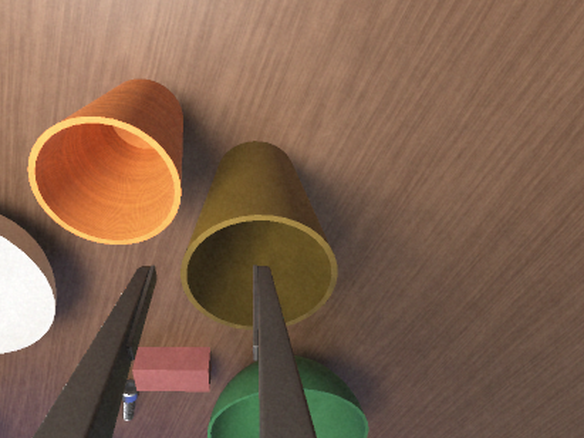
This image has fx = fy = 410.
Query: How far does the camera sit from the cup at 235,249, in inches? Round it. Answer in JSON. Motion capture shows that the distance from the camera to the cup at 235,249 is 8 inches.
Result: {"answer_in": 8}
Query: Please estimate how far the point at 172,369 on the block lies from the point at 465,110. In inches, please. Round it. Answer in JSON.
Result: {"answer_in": 10}
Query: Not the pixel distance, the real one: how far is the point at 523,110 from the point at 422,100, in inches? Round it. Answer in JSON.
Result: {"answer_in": 2}
